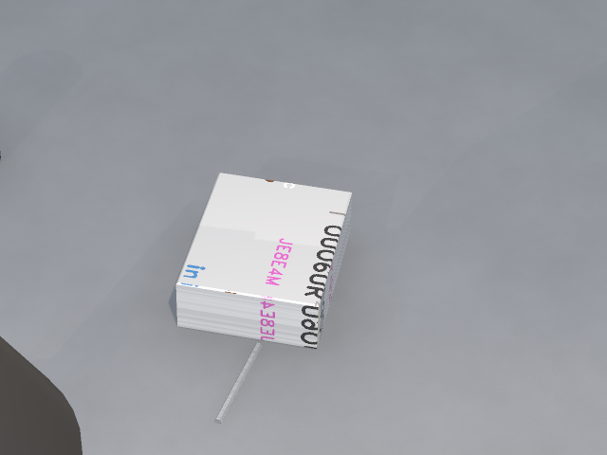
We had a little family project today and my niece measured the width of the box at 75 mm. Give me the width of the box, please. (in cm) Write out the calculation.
Real size = 7.5 cm (given)
So the width is 7.5 cm.
